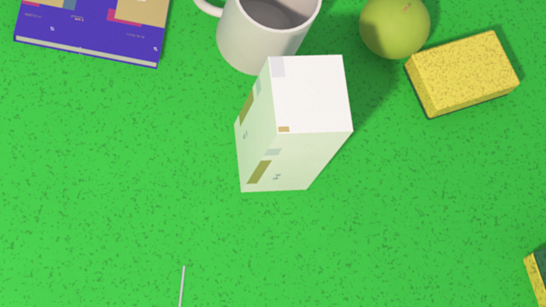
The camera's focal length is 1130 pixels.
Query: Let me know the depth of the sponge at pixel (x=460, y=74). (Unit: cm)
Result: 114.6
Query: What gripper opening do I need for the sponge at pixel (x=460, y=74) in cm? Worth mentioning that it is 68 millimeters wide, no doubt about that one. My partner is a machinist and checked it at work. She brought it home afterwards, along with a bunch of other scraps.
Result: 6.8
